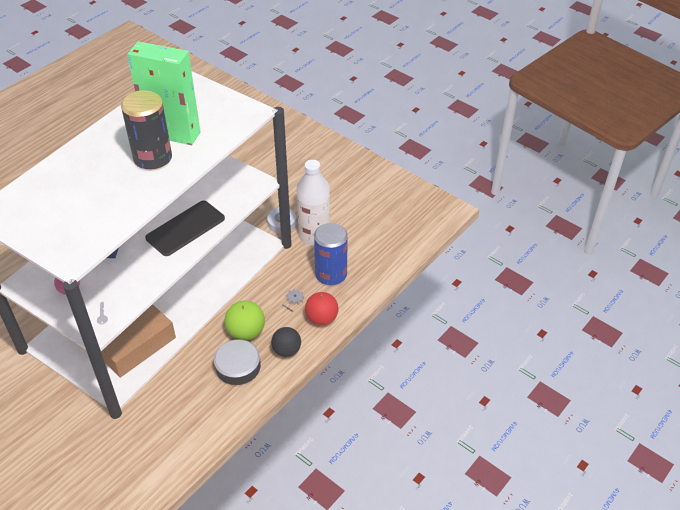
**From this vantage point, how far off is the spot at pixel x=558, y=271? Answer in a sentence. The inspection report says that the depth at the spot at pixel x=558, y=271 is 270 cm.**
Along the camera's viewing axis, the spot at pixel x=558, y=271 is 270 cm out.

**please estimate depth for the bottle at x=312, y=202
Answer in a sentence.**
Along the camera's viewing axis, the bottle at x=312, y=202 is 175 cm out.

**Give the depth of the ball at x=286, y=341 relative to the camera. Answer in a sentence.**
The distance between the lens and the ball at x=286, y=341 is 161 cm.

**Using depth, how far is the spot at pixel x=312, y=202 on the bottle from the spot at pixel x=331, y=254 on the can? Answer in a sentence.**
As the crow flies, the spot at pixel x=312, y=202 on the bottle to the spot at pixel x=331, y=254 on the can is 13 cm.

